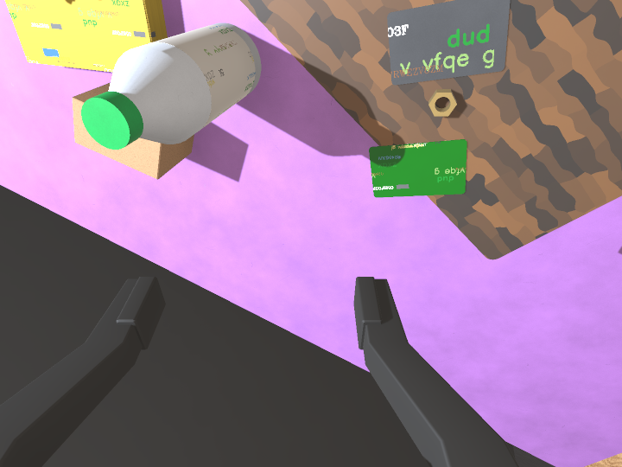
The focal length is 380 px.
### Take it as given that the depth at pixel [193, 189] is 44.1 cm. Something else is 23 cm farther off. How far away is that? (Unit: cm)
67.1 cm.

